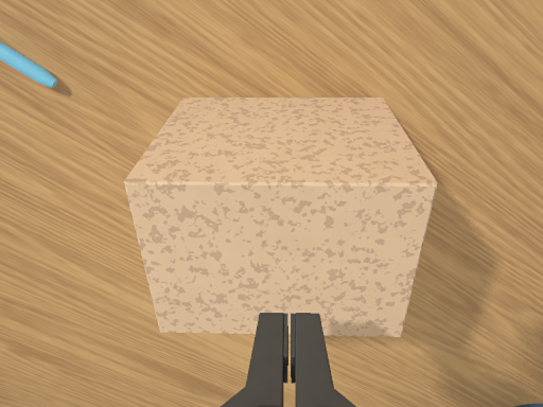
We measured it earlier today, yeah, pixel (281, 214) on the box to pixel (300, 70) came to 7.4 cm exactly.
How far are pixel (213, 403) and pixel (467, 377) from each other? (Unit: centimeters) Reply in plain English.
The segment joining pixel (213, 403) and pixel (467, 377) has a length of 16.8 cm.
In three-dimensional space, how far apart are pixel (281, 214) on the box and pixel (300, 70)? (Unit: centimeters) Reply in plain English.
A string stretched from pixel (281, 214) on the box to pixel (300, 70) would measure 7.4 cm.
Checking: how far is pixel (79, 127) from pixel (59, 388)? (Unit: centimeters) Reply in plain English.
Straight-line distance, pixel (79, 127) to pixel (59, 388): 20 cm.
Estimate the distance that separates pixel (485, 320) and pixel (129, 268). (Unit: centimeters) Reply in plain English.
In the real scene, pixel (485, 320) and pixel (129, 268) are separated by 19.9 cm, point to point.
